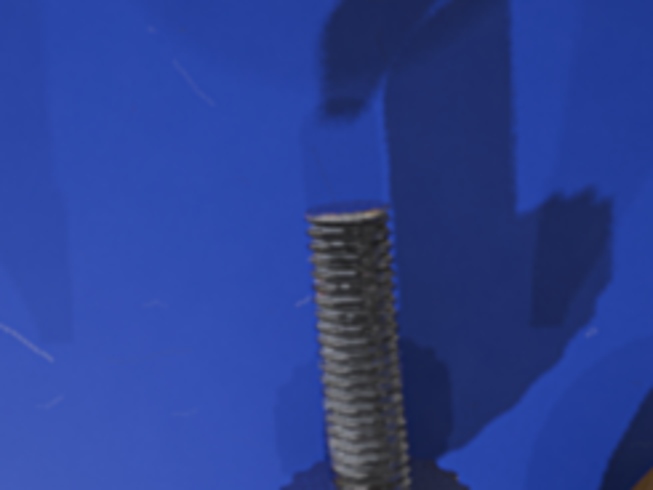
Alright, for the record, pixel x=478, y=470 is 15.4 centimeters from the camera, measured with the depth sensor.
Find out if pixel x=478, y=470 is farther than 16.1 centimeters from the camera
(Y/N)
N
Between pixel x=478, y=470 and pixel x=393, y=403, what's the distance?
about 3.9 centimeters
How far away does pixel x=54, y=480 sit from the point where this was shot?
about 14.3 centimeters
